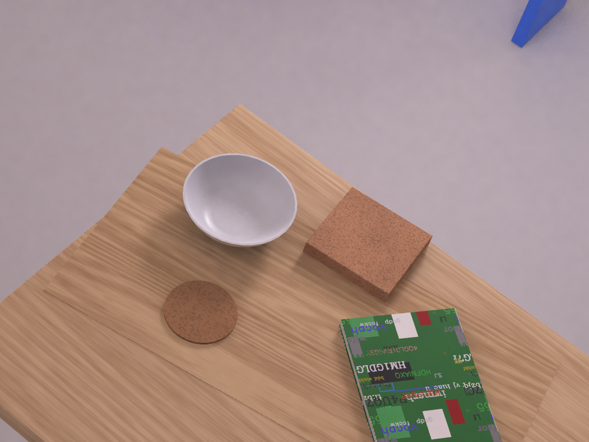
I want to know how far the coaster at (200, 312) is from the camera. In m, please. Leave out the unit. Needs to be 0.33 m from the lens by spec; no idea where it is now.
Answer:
1.84
